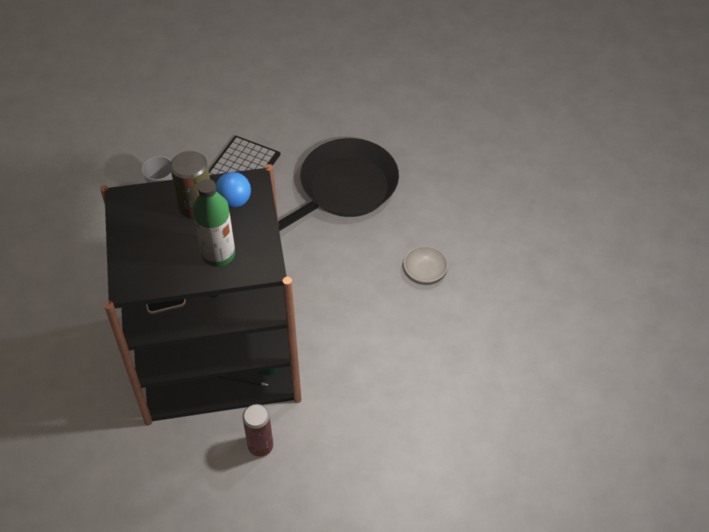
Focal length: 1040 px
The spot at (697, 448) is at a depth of 7 feet.
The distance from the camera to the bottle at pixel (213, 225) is 5.8 feet.
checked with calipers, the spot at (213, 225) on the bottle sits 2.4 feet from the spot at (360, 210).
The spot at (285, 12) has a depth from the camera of 9 feet.
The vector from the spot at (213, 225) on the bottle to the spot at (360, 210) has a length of 2.4 feet.
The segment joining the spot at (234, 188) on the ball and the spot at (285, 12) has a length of 3.6 feet.
